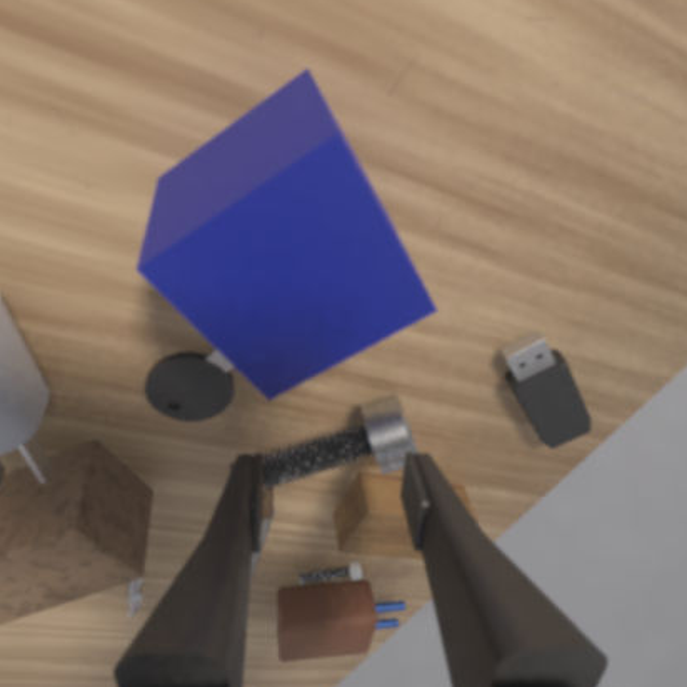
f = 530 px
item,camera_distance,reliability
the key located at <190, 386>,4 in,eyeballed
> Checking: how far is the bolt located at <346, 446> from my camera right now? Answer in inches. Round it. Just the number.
6
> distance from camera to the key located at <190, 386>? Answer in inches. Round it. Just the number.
6
